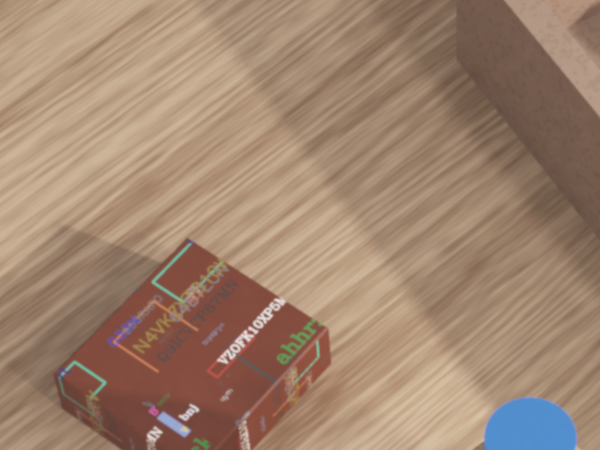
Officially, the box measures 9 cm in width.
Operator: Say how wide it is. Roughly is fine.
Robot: 9 cm.
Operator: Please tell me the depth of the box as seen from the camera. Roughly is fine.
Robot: About 102 cm.
